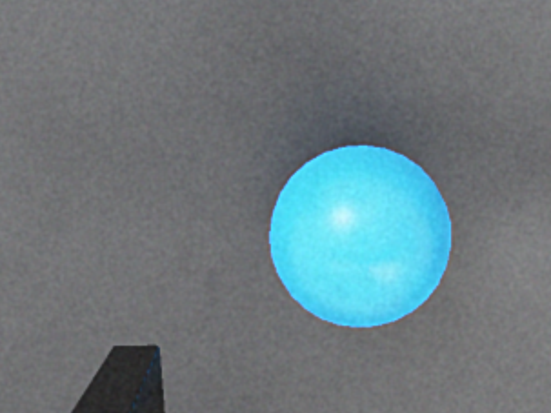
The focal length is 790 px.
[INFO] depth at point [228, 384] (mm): 243
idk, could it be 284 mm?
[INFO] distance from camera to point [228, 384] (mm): 243
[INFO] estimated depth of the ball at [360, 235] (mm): 179
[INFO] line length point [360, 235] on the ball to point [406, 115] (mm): 52
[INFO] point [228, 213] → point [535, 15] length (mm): 99
